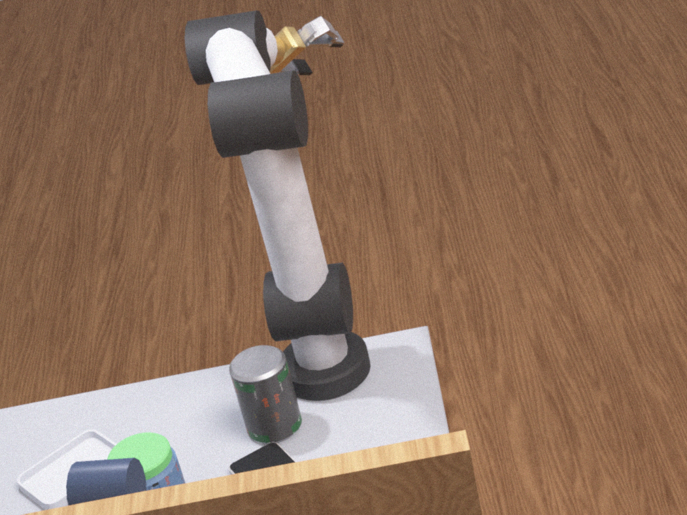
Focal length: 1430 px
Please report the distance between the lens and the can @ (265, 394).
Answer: 180 centimeters
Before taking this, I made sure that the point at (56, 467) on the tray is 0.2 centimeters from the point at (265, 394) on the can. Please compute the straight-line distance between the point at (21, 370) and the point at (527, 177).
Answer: 145 centimeters
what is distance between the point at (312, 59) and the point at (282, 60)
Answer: 276 centimeters
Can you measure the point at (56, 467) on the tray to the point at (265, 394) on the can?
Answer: I think there's been a mix-up: it looks like 31 centimeters, not 0.2 centimeters.
